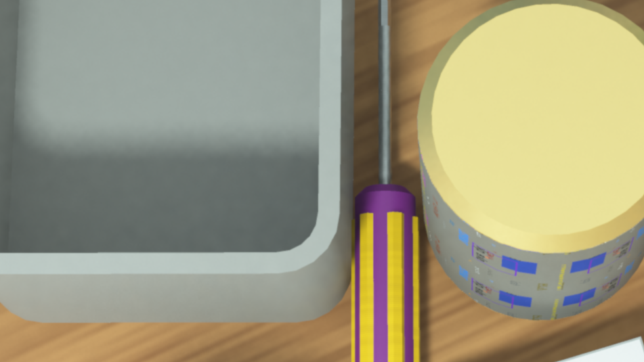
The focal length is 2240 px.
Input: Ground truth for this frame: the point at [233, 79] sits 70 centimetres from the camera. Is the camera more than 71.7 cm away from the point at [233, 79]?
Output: no
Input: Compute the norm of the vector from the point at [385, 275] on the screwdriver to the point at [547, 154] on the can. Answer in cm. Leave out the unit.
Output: 9.8
